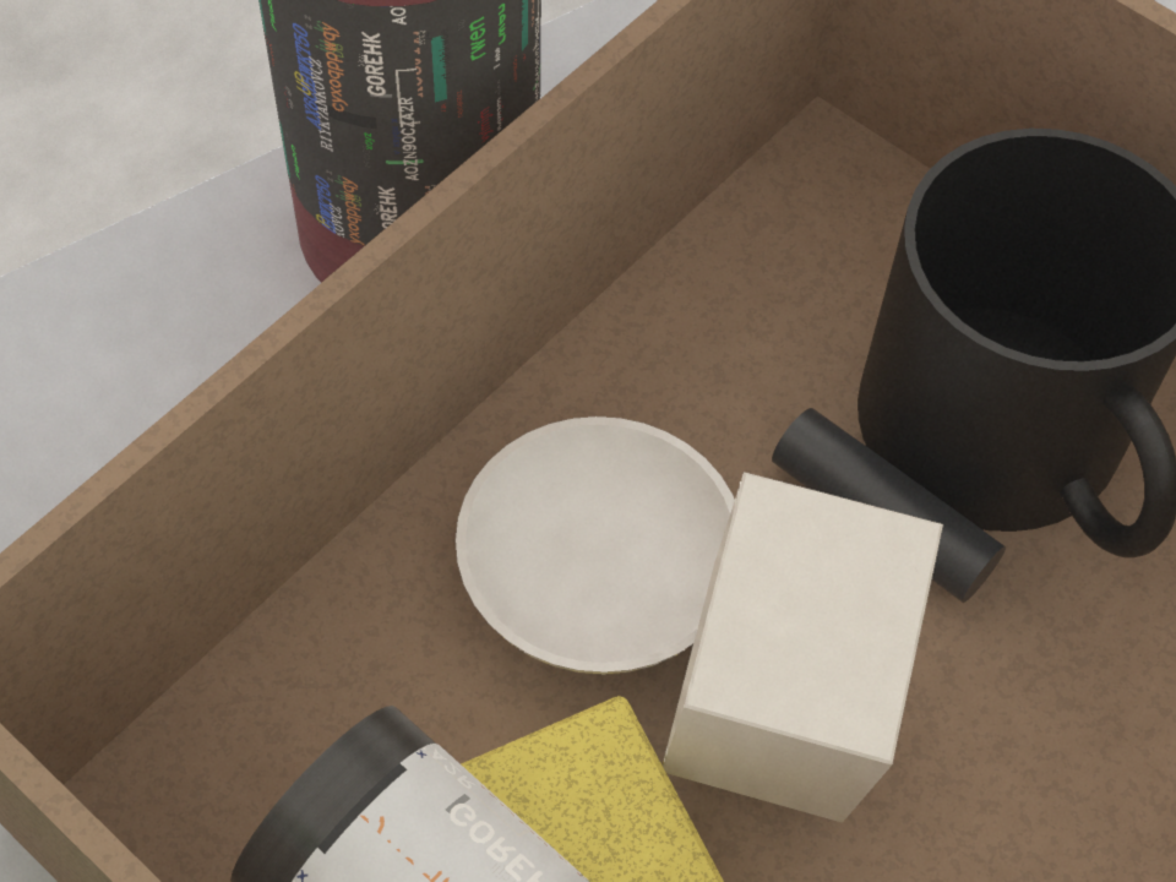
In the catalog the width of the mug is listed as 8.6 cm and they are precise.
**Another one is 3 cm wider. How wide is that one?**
11.6 cm

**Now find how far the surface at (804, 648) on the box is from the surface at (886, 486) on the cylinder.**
Approximately 12.5 cm

